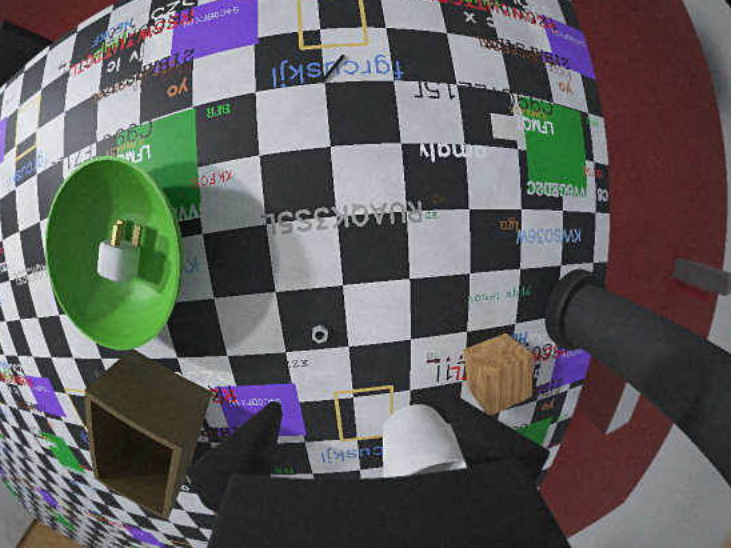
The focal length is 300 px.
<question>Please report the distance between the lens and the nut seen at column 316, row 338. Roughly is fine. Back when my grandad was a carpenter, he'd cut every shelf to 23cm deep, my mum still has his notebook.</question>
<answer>~25cm.</answer>
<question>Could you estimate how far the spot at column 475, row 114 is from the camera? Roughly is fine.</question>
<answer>~22cm.</answer>
